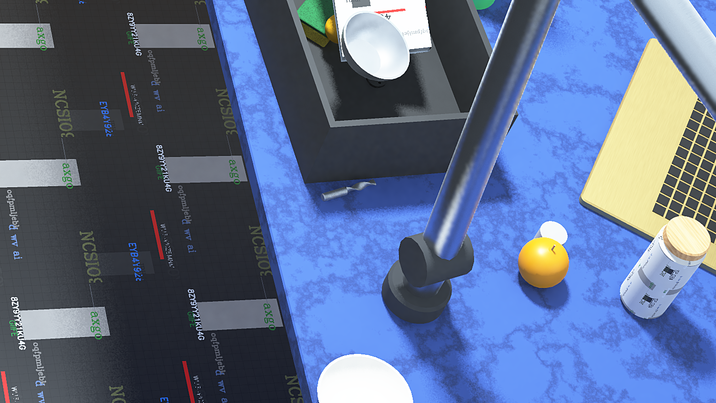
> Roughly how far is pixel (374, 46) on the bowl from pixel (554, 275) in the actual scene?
0.38 meters
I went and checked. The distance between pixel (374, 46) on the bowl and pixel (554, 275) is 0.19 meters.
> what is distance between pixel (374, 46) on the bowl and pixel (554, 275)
0.19 meters
